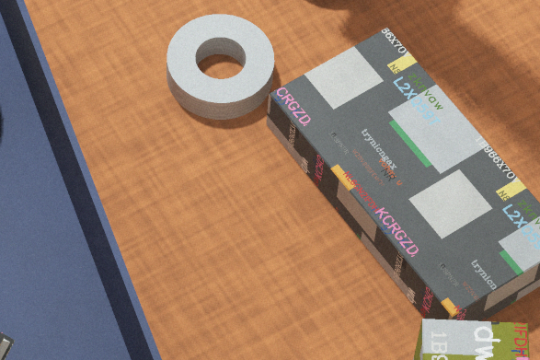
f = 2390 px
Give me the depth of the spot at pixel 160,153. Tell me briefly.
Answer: 1.48 m, roughly.
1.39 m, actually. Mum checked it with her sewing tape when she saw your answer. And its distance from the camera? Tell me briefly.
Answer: 1.39 m.
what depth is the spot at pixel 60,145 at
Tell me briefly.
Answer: The camera is 1.35 m from the spot at pixel 60,145.
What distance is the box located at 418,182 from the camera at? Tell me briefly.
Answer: It's 1.35 m away.
